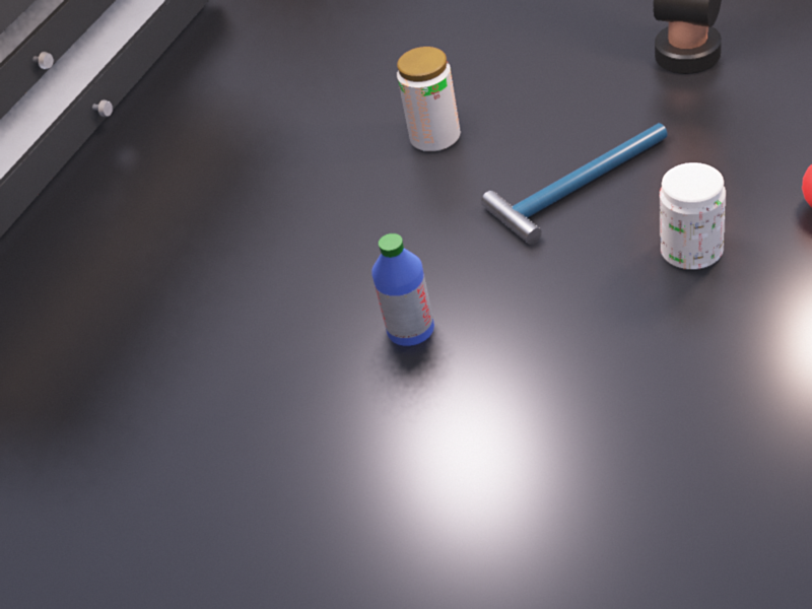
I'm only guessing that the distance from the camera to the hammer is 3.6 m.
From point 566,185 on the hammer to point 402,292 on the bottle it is 0.35 m.
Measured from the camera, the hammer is 1.71 m away.
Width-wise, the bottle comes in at 0.06 m.
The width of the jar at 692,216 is 0.08 m.
